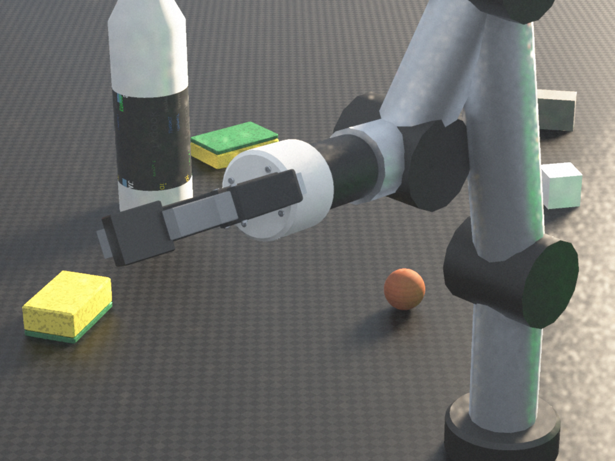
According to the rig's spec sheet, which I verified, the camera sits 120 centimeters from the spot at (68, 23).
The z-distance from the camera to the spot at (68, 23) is 120 centimeters.
